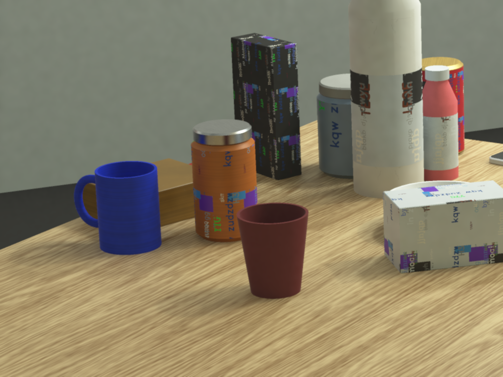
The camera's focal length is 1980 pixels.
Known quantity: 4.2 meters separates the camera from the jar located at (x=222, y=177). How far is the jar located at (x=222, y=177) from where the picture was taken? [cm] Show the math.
Distance ≈ 420.0 cm (your figure)
So the depth is 420.0 cm.
